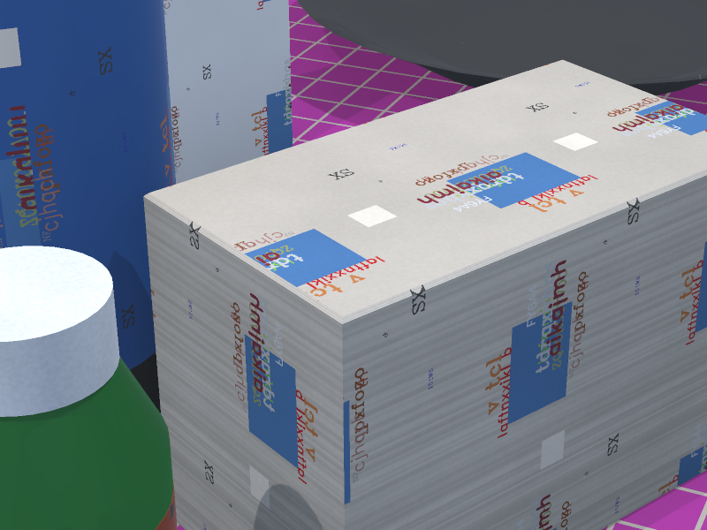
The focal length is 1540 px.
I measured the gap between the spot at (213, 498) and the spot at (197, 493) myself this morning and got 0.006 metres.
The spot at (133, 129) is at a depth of 0.272 metres.
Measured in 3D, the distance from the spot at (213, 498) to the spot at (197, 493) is 0.006 metres.
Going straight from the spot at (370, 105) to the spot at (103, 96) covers 0.239 metres.
